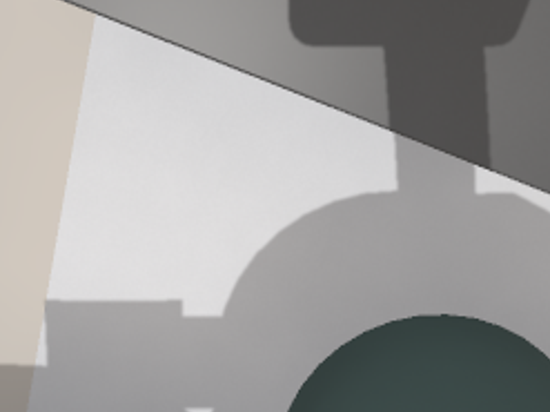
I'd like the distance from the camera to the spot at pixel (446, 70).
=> 179mm
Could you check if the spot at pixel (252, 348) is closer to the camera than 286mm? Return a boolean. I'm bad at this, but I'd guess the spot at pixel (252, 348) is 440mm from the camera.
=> true
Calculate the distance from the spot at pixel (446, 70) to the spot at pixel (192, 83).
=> 74mm
